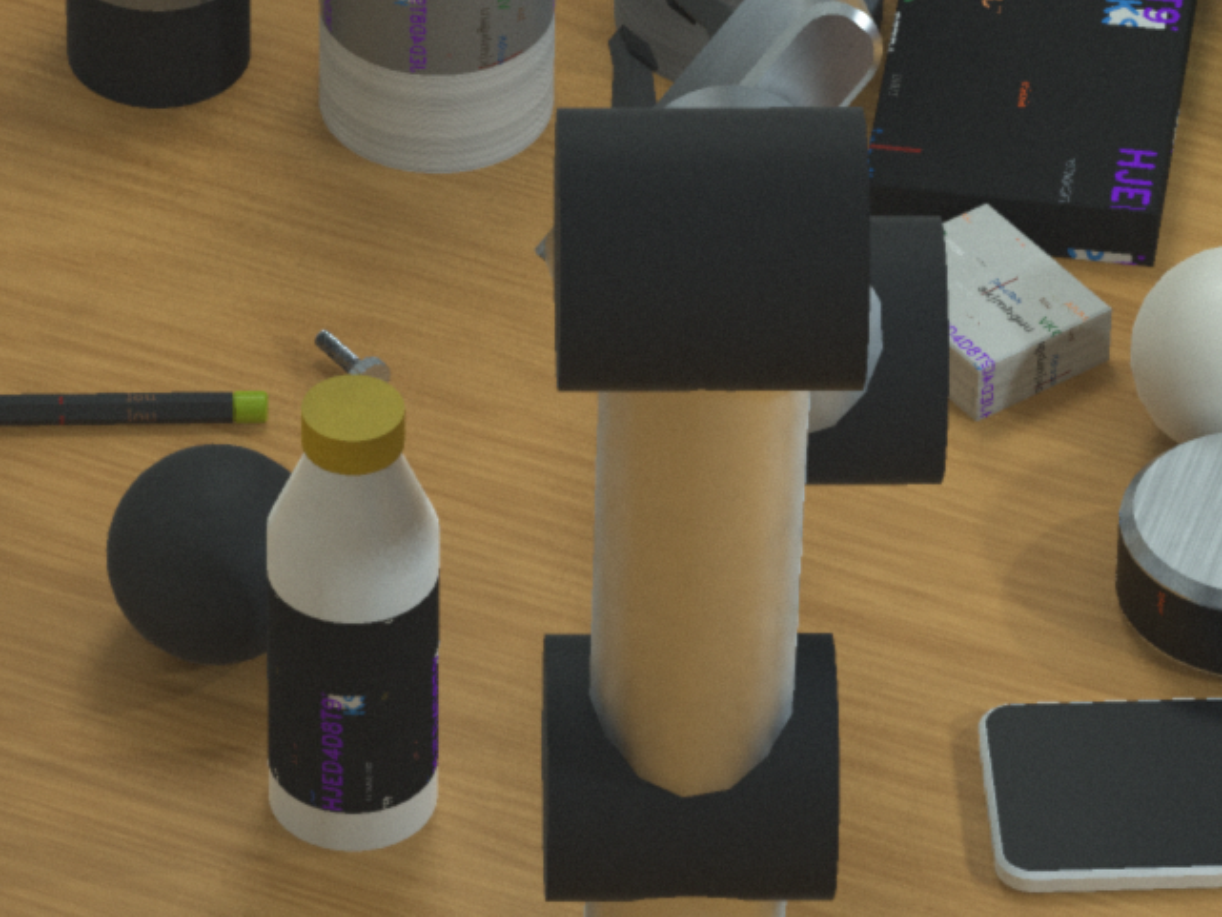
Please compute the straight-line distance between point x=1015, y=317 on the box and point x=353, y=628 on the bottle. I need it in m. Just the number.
0.3
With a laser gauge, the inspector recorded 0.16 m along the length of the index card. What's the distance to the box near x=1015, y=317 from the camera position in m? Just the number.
3.2
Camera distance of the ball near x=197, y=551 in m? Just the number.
3.1
